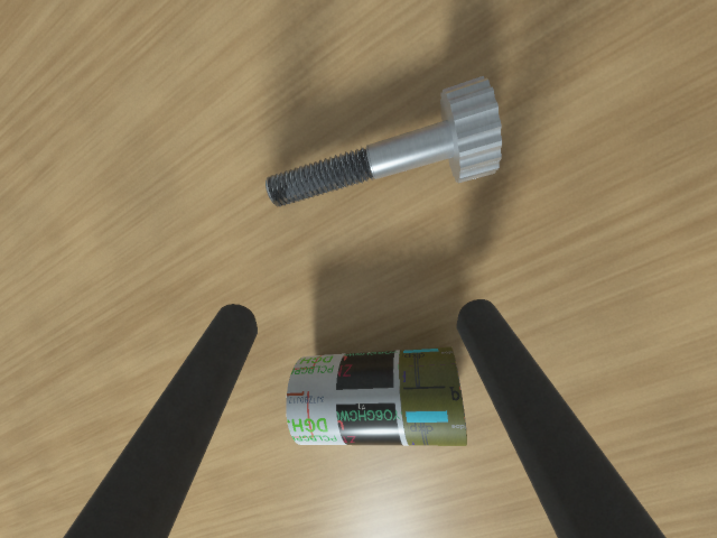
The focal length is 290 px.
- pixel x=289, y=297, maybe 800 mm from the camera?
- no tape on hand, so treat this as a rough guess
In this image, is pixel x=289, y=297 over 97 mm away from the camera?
Yes.
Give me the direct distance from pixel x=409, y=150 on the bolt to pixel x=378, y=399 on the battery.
82 mm.
